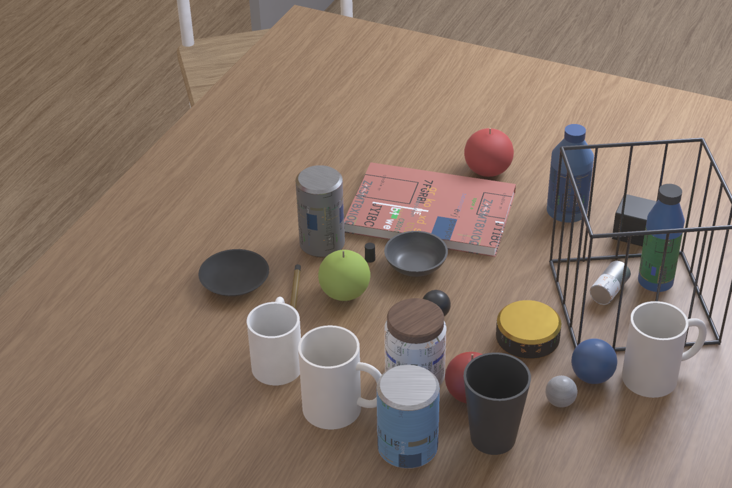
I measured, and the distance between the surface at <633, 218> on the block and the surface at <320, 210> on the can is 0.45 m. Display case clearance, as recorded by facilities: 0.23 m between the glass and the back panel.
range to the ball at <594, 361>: 1.65 m
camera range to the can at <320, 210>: 1.83 m
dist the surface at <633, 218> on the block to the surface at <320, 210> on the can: 0.45 m
